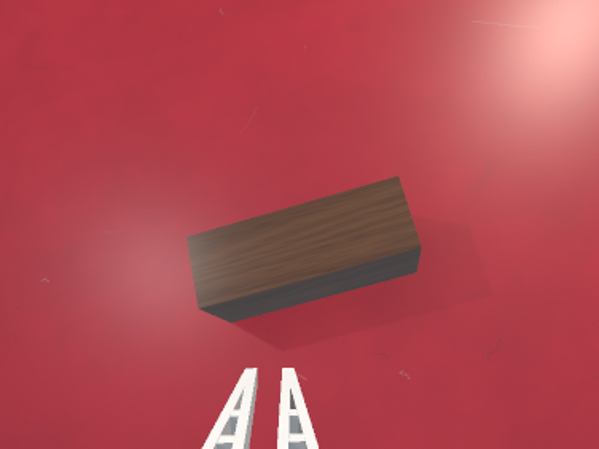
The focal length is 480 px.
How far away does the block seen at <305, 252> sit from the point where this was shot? 22 centimetres
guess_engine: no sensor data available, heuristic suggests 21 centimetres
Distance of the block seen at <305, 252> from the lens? 22 centimetres
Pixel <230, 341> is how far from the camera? 26.1 centimetres
